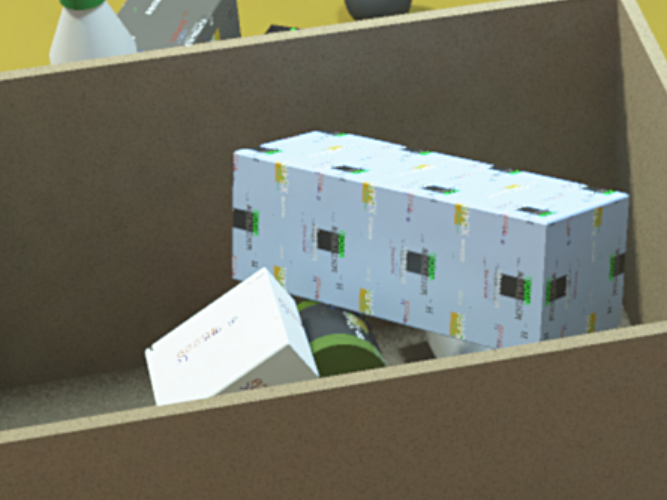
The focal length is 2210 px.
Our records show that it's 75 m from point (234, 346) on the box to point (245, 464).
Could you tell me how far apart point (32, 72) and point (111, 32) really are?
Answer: 186 mm
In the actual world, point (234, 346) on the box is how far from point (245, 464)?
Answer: Roughly 75 mm. The 75 m figure must have the wrong number or unit.
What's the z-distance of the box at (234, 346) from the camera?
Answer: 1071 mm
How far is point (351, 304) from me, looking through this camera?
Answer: 1124 mm
